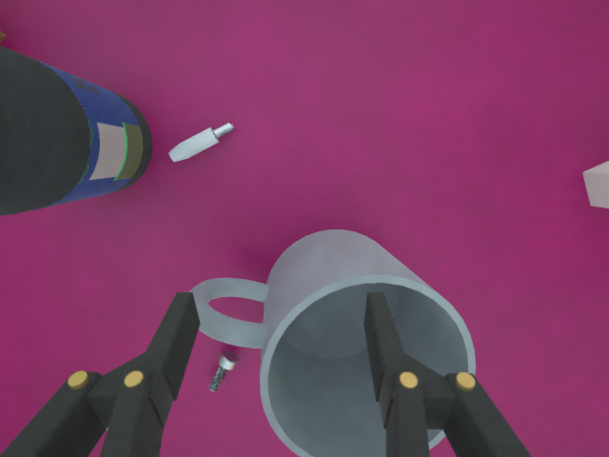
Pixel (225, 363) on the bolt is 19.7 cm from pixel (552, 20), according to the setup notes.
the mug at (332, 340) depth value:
16.4 cm.
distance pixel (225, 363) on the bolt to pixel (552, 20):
19.7 cm.
